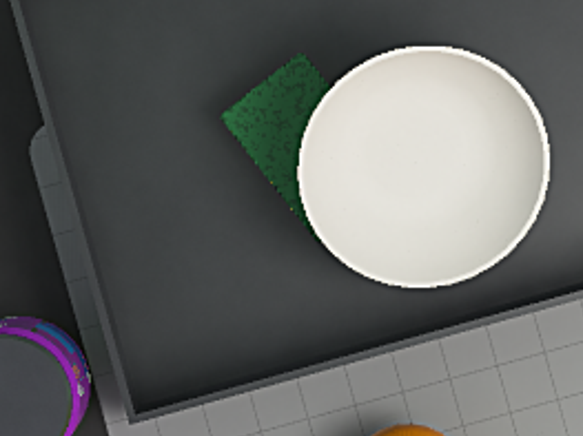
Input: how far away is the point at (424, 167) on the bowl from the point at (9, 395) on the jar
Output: 0.29 m
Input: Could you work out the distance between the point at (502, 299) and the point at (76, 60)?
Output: 0.29 m
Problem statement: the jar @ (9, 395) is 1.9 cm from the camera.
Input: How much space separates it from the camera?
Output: 1.9 cm can't be right. It looks like about 1.87 m.
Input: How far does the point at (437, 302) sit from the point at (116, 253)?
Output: 0.19 m
